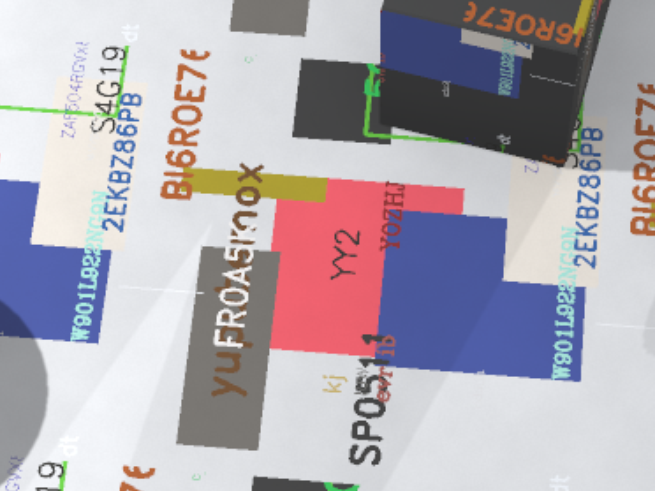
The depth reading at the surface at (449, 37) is 96 centimetres.
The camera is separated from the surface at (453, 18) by 96 centimetres.
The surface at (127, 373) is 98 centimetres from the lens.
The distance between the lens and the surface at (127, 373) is 98 centimetres.
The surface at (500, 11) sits 96 centimetres from the camera.
